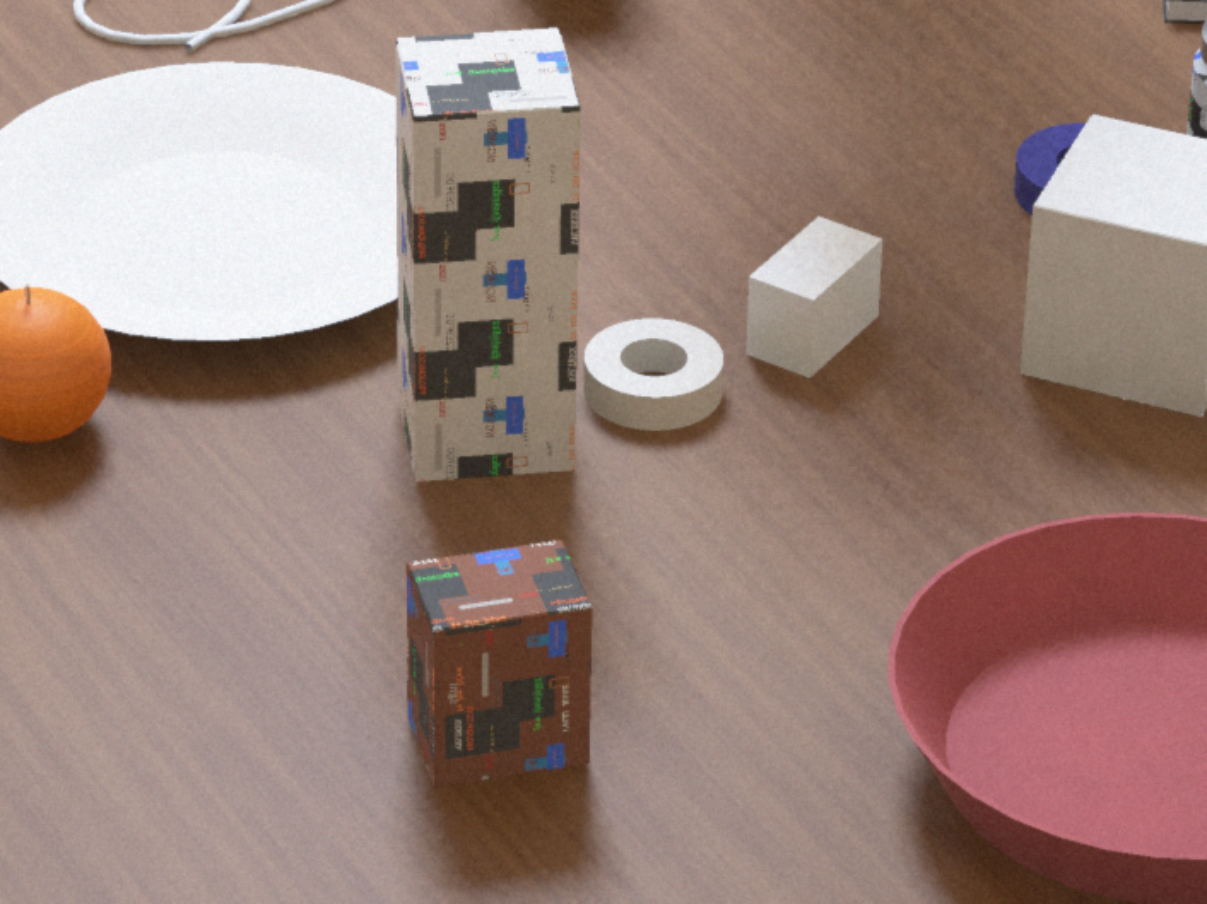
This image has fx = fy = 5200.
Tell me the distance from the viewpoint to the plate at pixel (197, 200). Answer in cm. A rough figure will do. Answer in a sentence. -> Seen from the camera, the plate at pixel (197, 200) lies at a depth of 259 centimetres.
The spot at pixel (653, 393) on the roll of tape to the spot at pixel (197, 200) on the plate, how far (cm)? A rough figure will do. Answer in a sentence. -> A straight line from the spot at pixel (653, 393) on the roll of tape to the spot at pixel (197, 200) on the plate would be 29 centimetres long.
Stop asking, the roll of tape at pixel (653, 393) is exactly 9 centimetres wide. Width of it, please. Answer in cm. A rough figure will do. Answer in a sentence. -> The width of the roll of tape at pixel (653, 393) is 9 centimetres.
